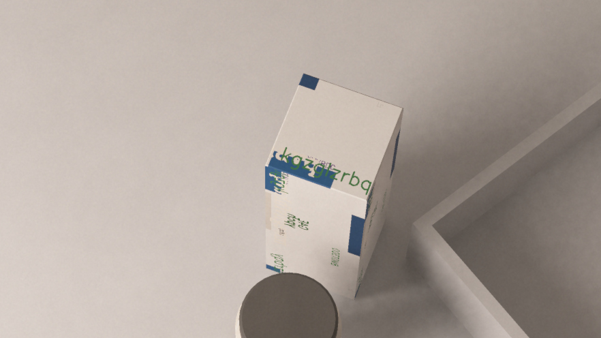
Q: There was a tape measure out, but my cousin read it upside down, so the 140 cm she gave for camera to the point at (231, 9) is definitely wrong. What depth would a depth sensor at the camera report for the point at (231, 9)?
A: 150 cm.
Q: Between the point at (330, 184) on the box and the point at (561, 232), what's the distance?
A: 27 cm.
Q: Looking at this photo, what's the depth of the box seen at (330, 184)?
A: 122 cm.
